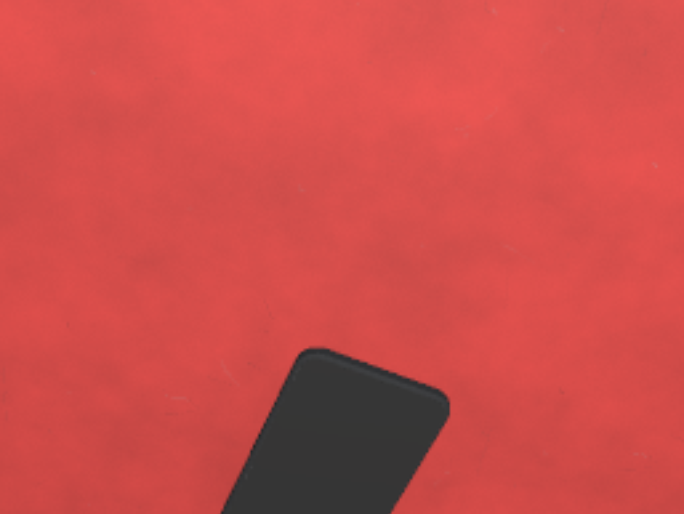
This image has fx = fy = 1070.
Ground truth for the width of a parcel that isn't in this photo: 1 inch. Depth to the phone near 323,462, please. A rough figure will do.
19 inches
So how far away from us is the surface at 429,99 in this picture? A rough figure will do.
16 inches
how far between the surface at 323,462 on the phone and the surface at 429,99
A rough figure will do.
7 inches
